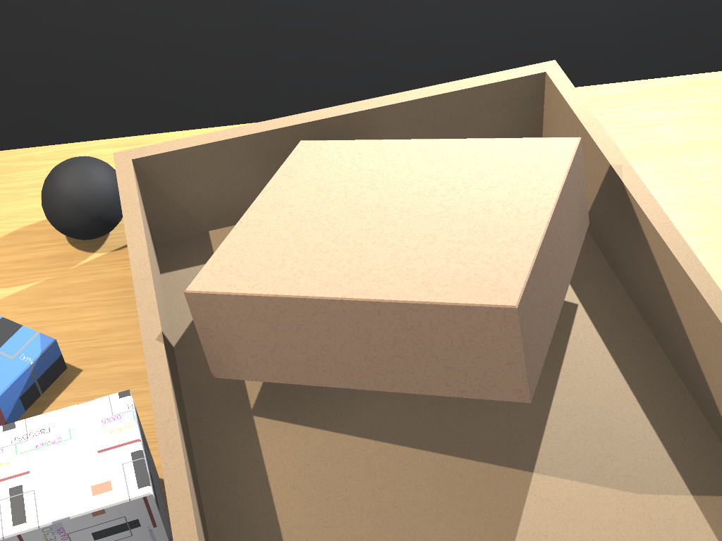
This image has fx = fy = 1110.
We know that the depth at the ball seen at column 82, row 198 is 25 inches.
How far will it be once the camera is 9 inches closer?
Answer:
It works out to 16 inches.
